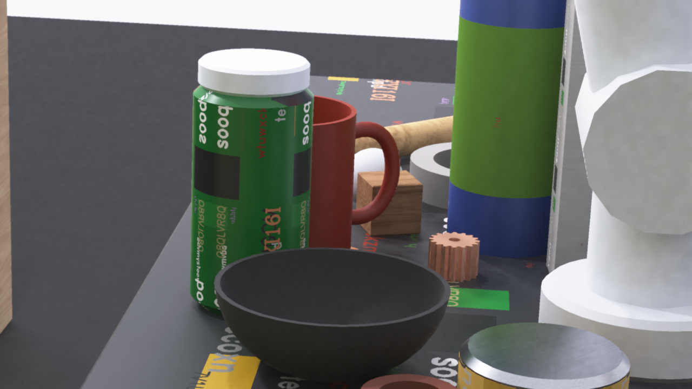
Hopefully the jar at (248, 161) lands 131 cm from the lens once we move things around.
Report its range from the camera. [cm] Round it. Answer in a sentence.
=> I'd say 94 cm.
